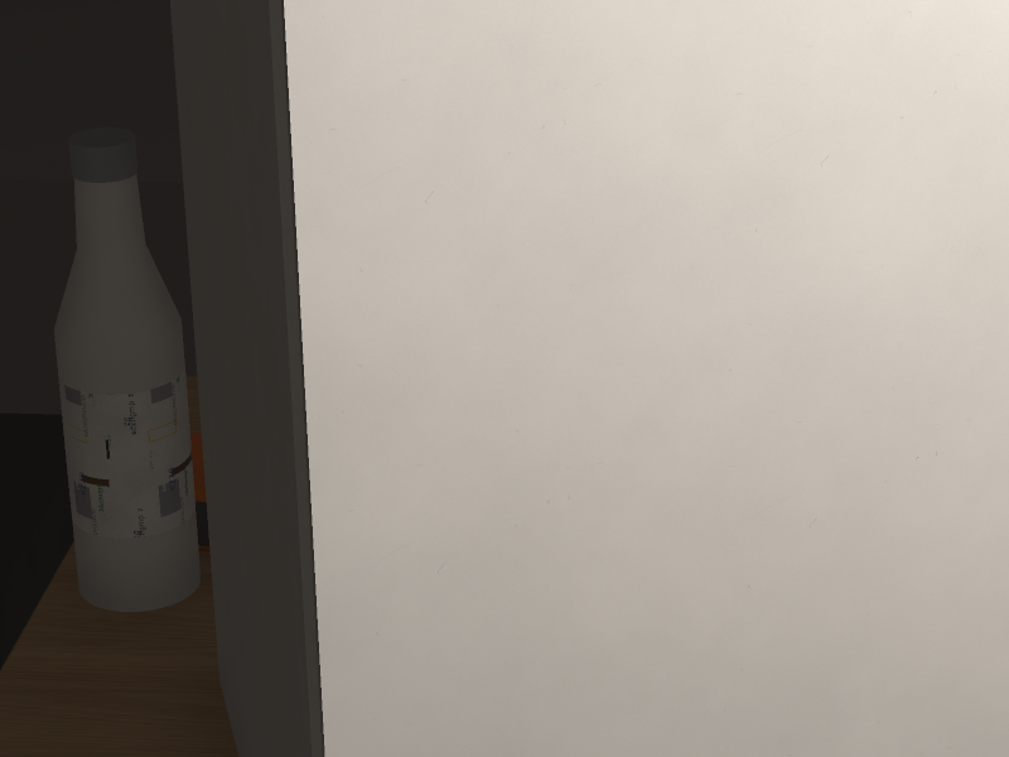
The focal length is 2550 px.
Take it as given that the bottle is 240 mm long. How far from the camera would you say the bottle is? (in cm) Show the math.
Actual size = 24.0 cm (from the question)
Edges: (99, 127), (143, 610)
Apparent size = √((143 - 99)² + (610 - 127)²) = 485 px
Distance from the camera = focal length × actual size / apparent size = 2550 × 24.0 / 485 = 126.2 cm
